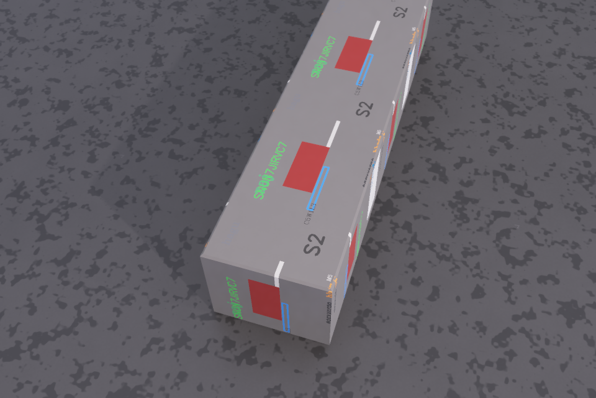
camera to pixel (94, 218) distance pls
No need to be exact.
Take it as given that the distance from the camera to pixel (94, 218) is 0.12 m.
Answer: You said it's 0.12 m.
